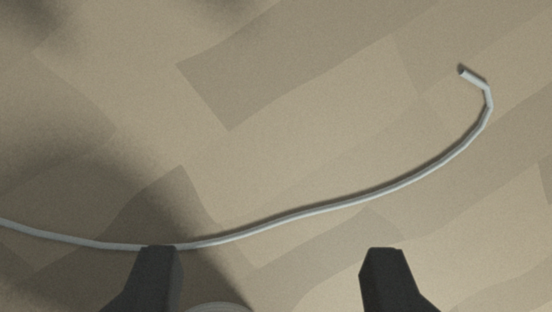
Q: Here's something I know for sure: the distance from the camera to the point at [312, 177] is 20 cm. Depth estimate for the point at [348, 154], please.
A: 19.7 cm
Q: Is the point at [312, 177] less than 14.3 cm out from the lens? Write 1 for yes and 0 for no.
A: 0
